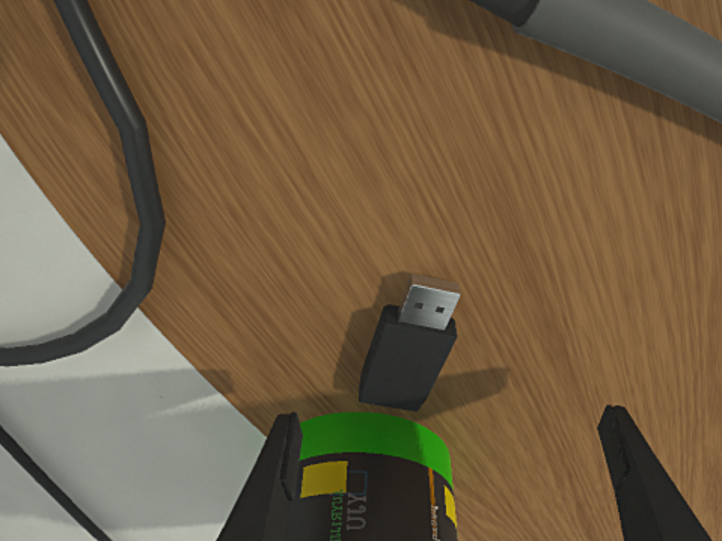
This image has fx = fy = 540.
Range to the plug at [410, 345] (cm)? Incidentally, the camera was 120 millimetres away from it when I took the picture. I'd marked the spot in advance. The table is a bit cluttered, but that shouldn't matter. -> It's 12 cm away.
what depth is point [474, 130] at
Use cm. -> It's 9.5 cm away.
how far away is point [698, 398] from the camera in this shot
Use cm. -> 14.2 cm.
